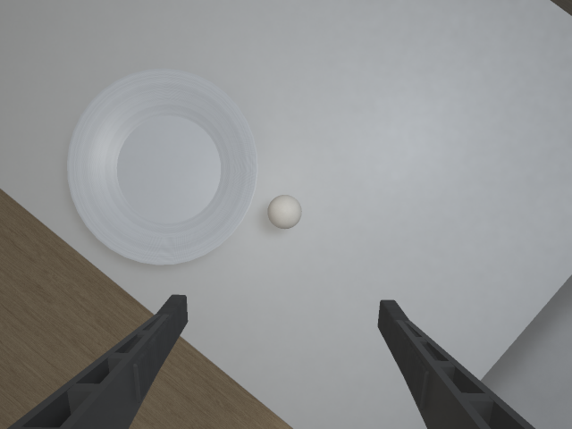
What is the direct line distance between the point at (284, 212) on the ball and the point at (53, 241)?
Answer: 1.446 m
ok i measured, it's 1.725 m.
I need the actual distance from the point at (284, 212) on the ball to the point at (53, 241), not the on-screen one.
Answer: 1.725 m
